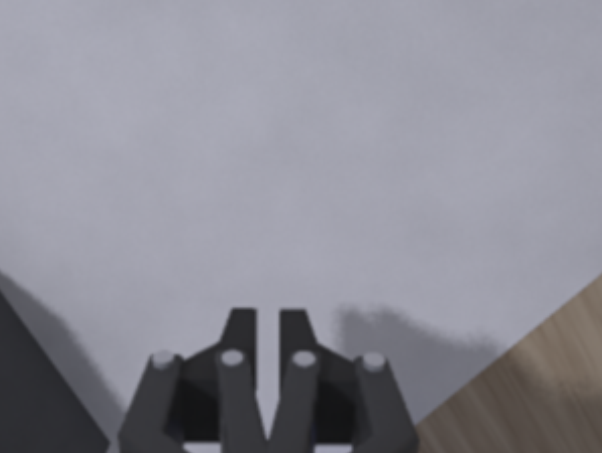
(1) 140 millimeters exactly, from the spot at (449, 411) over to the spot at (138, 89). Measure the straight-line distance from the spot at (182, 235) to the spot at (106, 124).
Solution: It comes to 37 millimeters.
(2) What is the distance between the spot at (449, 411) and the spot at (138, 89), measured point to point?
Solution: Straight line: 140 millimeters.
